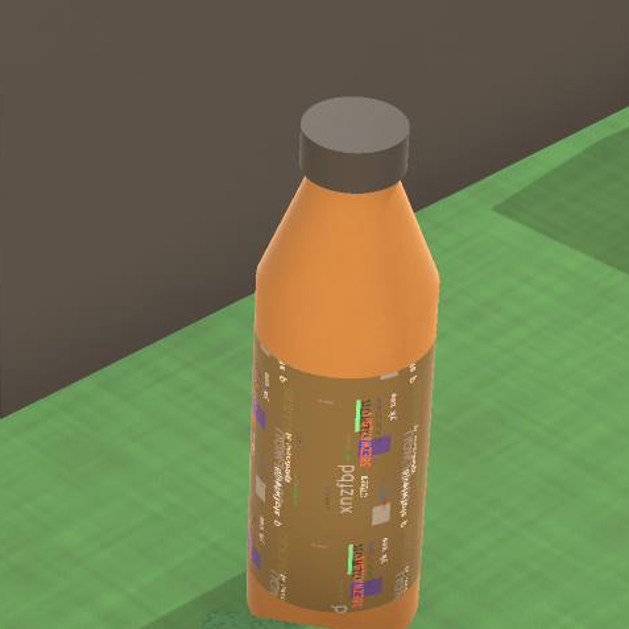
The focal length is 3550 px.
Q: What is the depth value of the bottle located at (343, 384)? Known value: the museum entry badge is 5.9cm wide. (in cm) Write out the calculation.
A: Real span ~ 5.1 cm
Edge pixels: (253, 360), (433, 371)
Span in the image = sqrt((433 - 253)**2 + (371 - 360)**2) = 180 px
Distance from the camera = focal length * real span / span in the image = 3550 * 5.1 / 180 = 100.6 cm
